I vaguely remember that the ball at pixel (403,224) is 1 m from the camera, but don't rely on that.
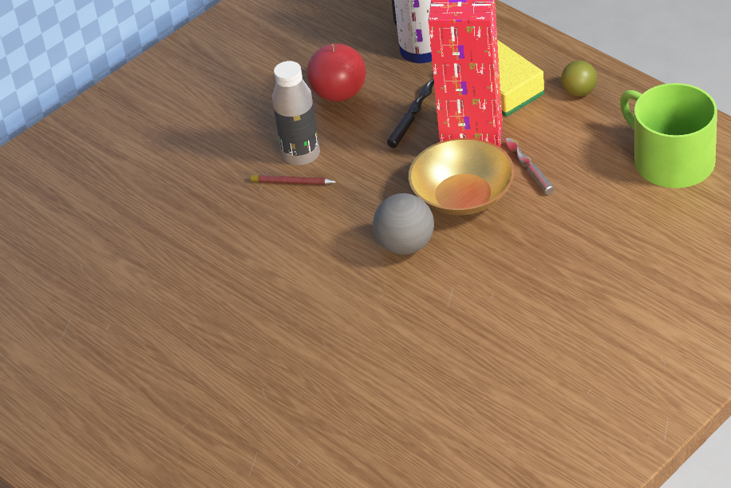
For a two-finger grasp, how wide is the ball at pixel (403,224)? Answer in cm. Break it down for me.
Depth ≈ 207.1 cm
Edges: (373, 224), (433, 224)
Apparent size = 433 - 373 = 60 px
Focal length ≈ 1920 px
Physical size = depth · apparent size / focal length = 207.1 · 60 / 1920 = 6.5 cm
